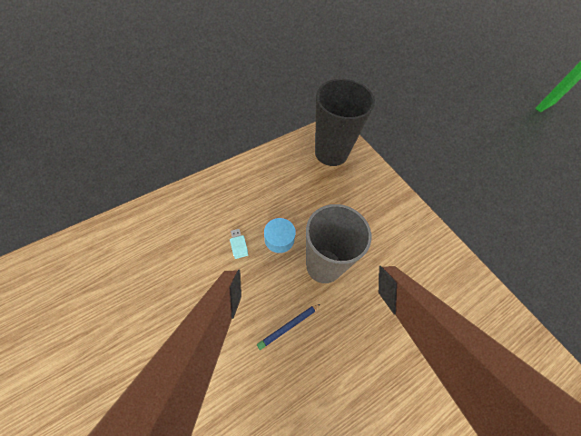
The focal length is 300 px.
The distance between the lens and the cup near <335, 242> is 36.7 centimeters.
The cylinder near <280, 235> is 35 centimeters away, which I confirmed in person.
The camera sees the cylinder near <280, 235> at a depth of 35 centimeters.
